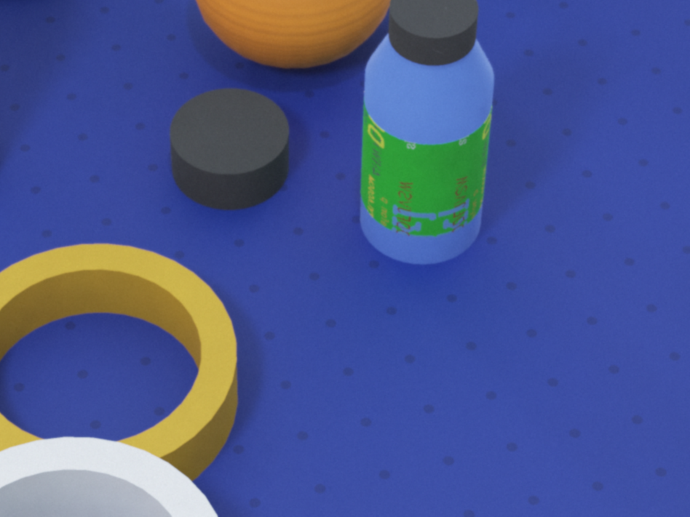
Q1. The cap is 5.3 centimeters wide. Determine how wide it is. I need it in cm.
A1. 5.3

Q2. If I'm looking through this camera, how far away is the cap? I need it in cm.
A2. 101.3

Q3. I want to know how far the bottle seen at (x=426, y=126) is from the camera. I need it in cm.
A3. 93.3

